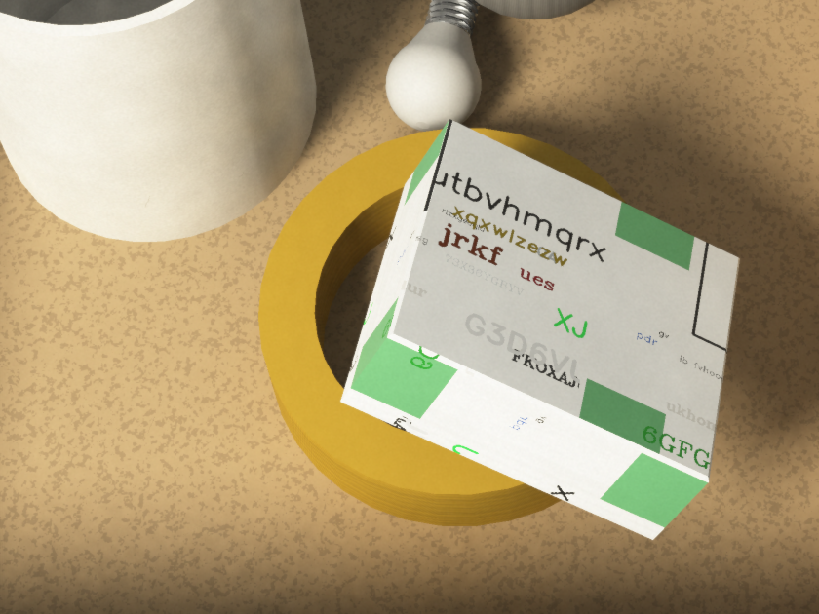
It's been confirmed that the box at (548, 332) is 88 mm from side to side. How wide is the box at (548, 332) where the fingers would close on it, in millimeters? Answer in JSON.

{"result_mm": 88}

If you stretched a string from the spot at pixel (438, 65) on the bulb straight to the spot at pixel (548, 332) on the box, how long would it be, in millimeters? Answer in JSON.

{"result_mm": 121}

